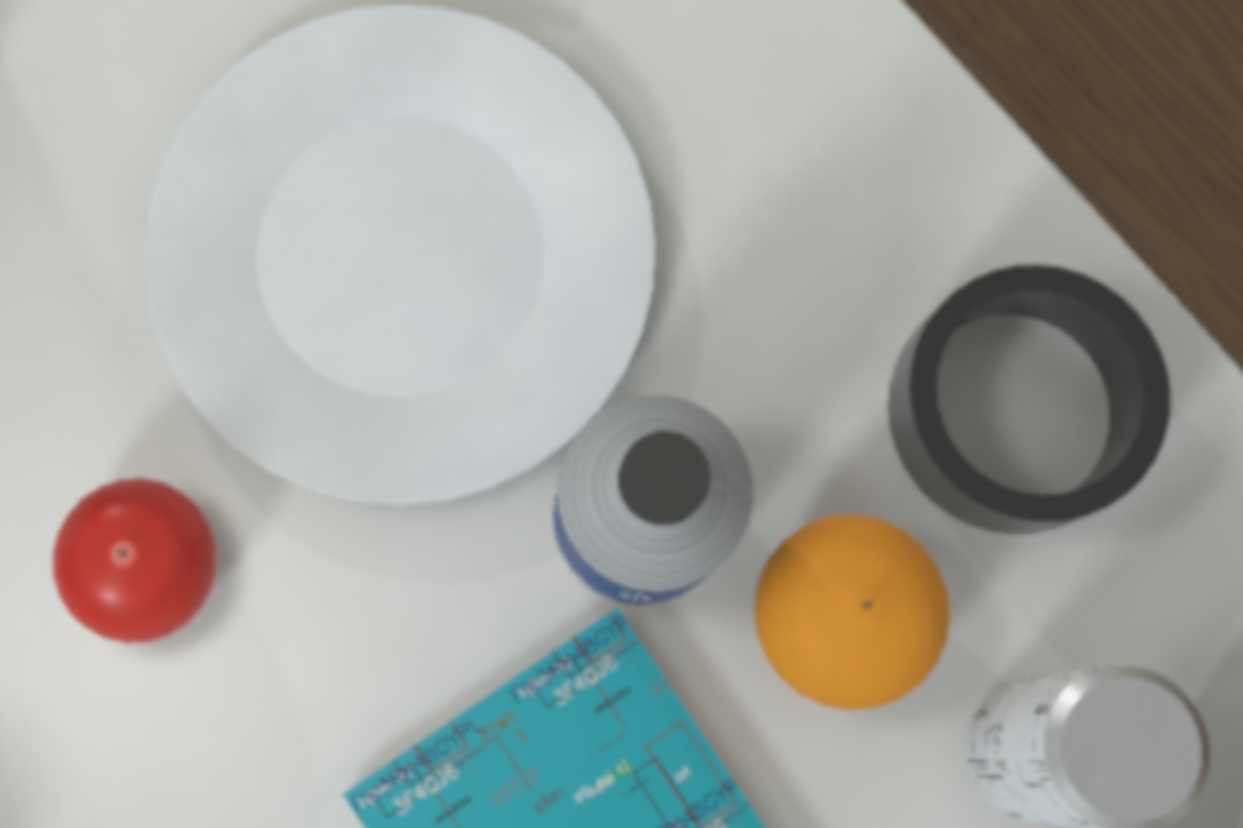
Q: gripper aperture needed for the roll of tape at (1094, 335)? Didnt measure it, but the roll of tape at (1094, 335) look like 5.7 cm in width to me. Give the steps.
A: Distance from the camera ~ 85.7 cm
Edge pixels: (902, 462), (1153, 336)
Size in the image = sqrt((1153 - 902)**2 + (462 - 336)**2) = 281 px
Focal length ~ 2290 px
Physical size = distance from the camera * size in the image / focal length = 85.7 * 281 / 2290 = 10.5 cm
